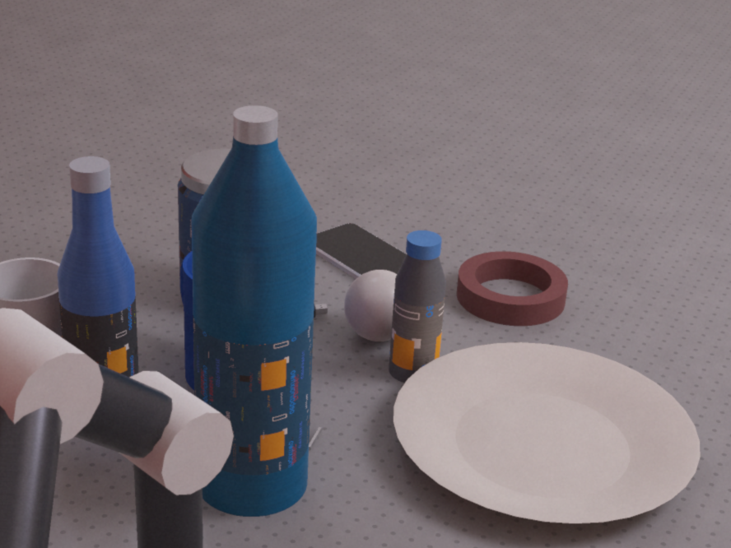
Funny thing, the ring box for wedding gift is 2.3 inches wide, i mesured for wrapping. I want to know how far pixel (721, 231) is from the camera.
around 56.9 inches
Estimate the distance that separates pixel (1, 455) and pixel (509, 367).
around 24.2 inches
